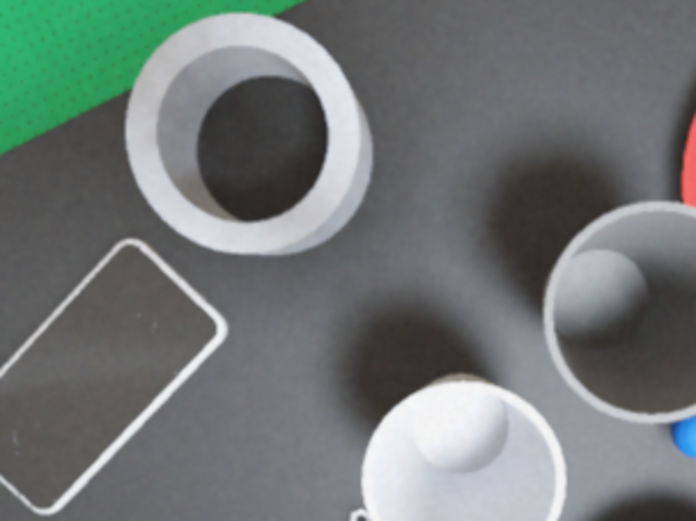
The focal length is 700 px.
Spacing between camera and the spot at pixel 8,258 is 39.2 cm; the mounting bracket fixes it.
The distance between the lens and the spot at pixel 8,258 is 39.2 cm.
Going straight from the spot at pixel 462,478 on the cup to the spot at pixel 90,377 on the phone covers 19.8 cm.
